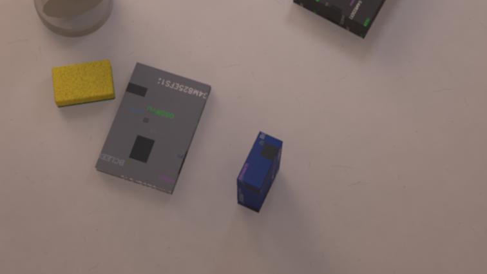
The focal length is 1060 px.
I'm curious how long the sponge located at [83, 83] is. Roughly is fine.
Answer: 10 cm
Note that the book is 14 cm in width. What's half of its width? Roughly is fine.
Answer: 7 cm
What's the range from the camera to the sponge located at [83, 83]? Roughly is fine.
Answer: 184 cm
